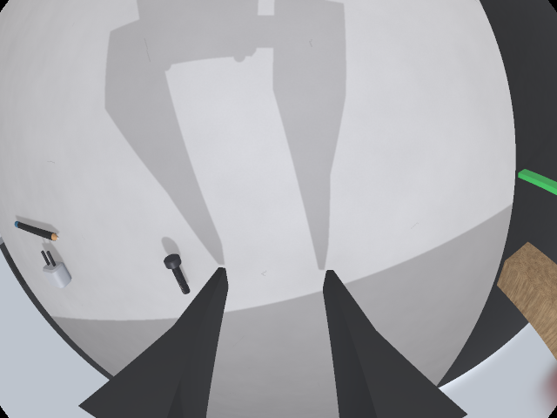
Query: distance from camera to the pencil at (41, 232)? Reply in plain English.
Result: Around 121 mm.
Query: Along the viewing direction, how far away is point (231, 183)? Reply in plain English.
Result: Around 108 mm.
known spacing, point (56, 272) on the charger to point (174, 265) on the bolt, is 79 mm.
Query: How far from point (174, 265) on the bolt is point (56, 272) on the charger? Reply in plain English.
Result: It's 79 mm, as stated.
